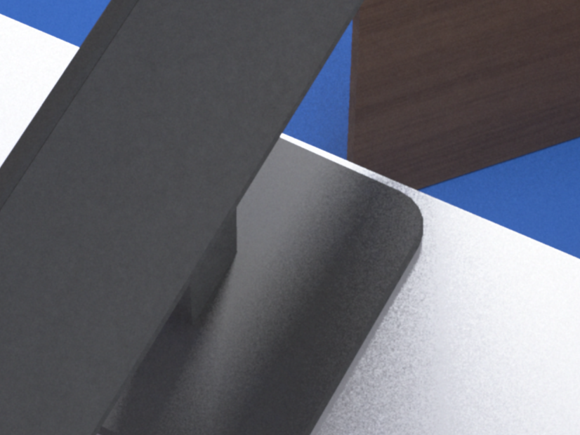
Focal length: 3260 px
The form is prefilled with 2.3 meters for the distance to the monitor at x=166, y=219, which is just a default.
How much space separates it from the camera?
1.69 meters
